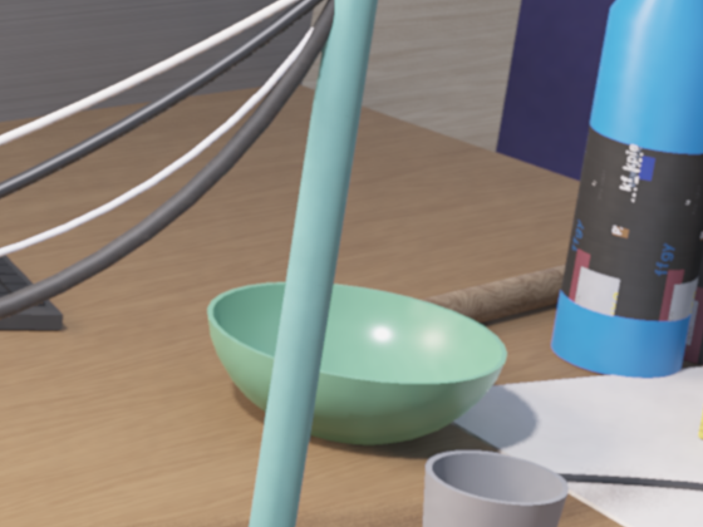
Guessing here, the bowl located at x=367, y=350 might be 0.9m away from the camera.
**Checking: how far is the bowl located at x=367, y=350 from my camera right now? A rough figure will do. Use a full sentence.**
The z-distance from the camera to the bowl located at x=367, y=350 is 2.1m.

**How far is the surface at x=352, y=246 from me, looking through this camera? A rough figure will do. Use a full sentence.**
The camera sees the surface at x=352, y=246 at a depth of 2.4m.

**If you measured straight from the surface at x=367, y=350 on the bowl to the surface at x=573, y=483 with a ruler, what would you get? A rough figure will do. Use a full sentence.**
In the real scene, the surface at x=367, y=350 on the bowl and the surface at x=573, y=483 are separated by 0.2m, point to point.

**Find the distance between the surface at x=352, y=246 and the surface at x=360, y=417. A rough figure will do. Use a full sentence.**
Measured point to point, the surface at x=352, y=246 and the surface at x=360, y=417 are 0.5m apart.

